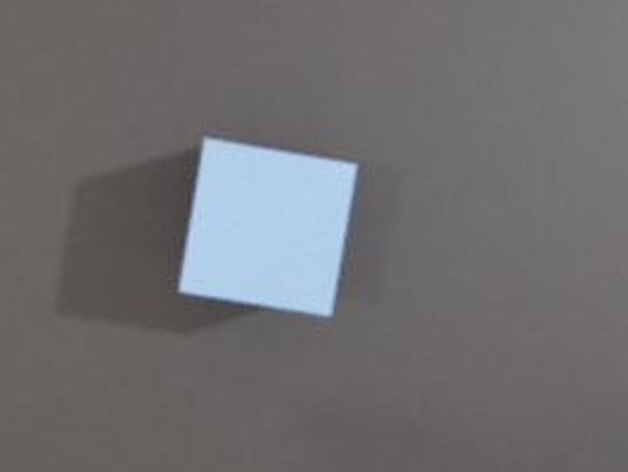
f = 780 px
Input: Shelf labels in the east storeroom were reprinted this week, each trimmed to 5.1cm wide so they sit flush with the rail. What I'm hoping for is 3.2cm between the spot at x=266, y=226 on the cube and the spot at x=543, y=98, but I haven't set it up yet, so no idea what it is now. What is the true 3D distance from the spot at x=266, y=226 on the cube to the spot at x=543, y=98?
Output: 11.7cm
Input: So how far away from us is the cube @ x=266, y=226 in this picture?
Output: 22.2cm
